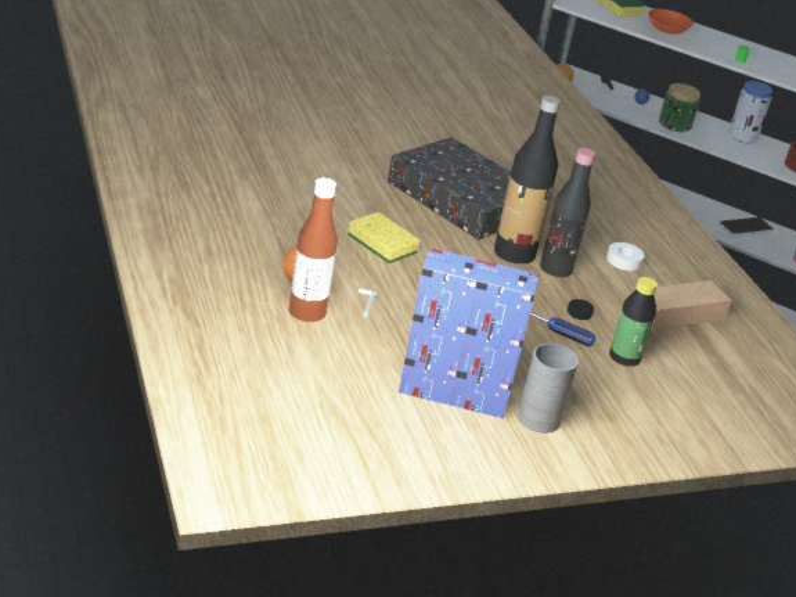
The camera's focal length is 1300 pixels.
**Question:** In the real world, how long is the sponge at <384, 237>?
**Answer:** I'd put the sponge at <384, 237> at 0.4 ft.

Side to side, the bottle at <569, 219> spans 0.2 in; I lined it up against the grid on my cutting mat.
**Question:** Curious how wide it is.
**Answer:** That 0.2 in doesn't fit this picture. I'd estimate 0.2 ft.

